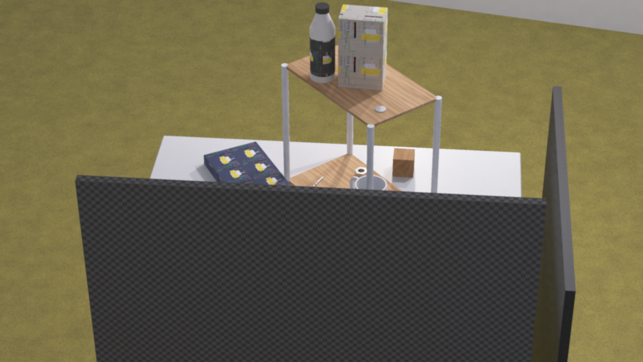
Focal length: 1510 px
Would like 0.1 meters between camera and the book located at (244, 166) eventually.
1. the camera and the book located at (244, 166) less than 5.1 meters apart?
yes
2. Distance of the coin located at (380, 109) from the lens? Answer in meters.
3.2 meters
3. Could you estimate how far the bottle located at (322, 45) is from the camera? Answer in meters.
3.2 meters
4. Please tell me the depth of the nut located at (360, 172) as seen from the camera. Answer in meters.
3.5 meters
